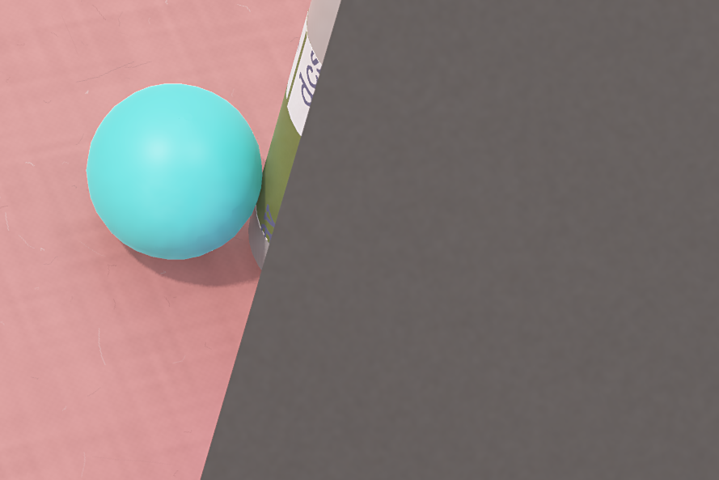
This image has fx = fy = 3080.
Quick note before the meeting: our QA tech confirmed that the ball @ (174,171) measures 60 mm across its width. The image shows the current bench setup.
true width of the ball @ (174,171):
60 mm
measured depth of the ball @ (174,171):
1041 mm
